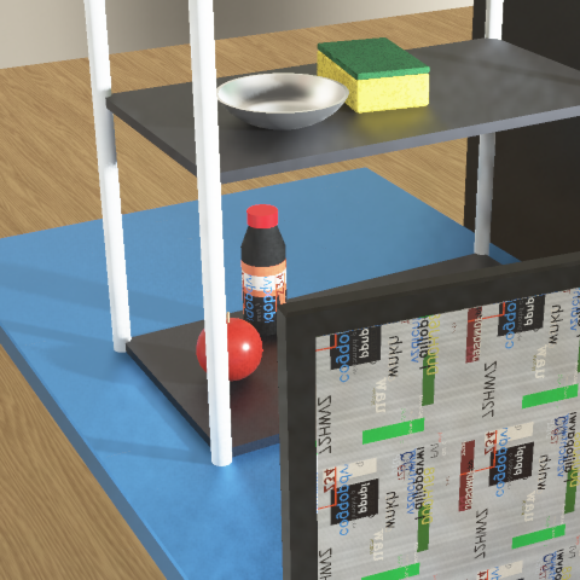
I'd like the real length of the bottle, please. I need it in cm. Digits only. 13.2
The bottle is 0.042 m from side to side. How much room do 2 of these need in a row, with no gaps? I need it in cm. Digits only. 8.4
